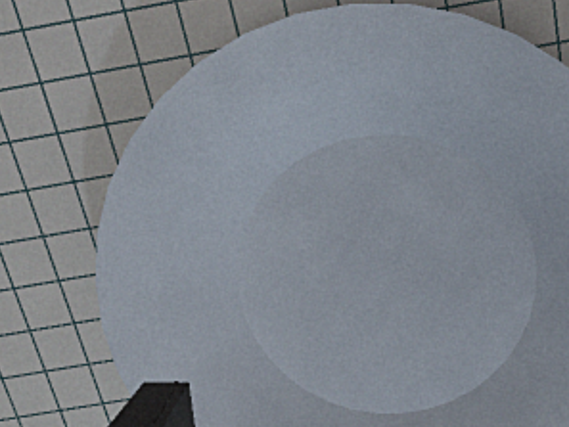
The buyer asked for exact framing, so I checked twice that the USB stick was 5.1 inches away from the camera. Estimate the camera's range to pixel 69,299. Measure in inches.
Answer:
9.1 inches.
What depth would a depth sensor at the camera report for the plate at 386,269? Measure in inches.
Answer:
8.1 inches.
